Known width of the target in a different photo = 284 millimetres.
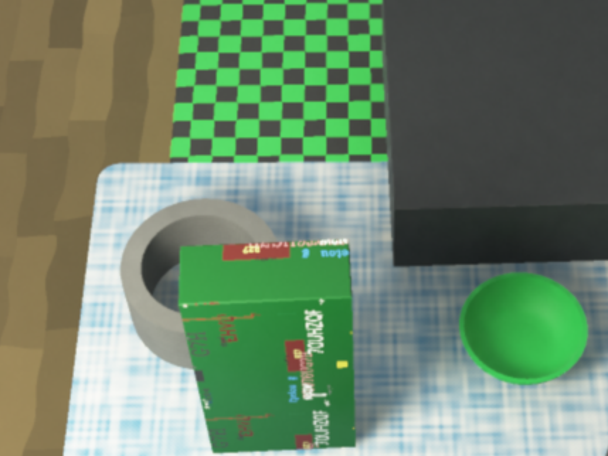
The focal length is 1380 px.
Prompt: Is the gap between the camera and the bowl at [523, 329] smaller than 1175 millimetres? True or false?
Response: True.

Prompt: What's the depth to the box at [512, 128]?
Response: 912 millimetres.

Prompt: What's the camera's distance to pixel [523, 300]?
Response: 906 millimetres.

